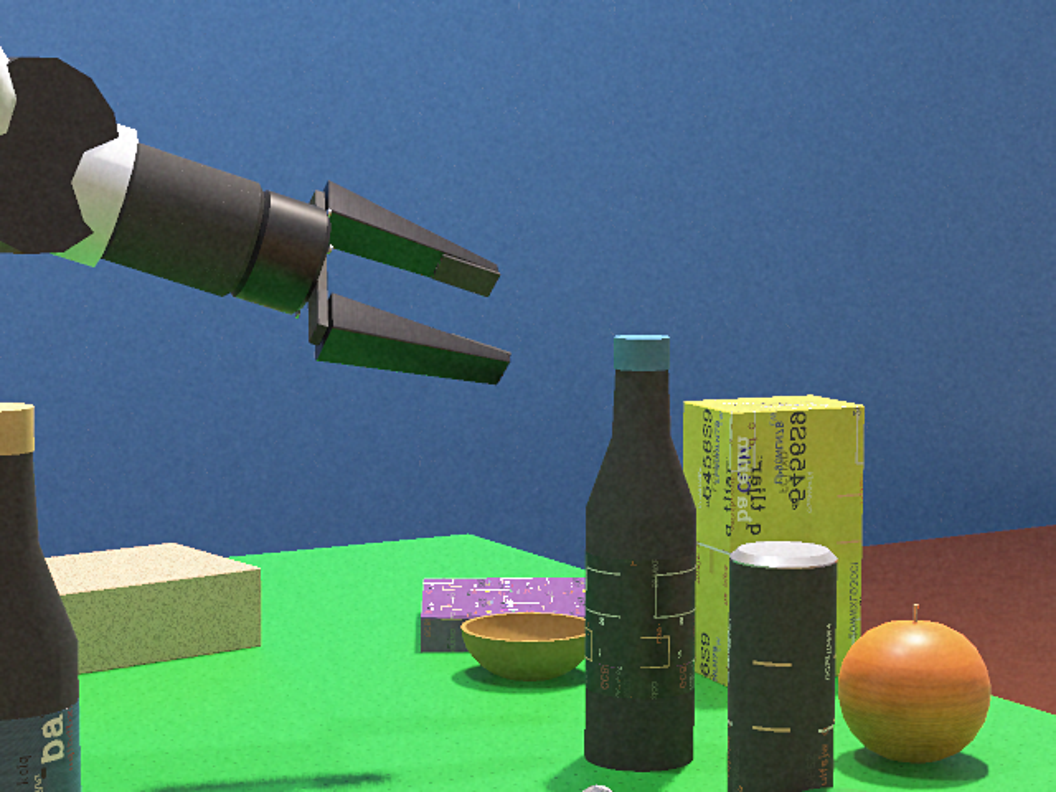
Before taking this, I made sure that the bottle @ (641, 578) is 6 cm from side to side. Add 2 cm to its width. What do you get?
8 cm
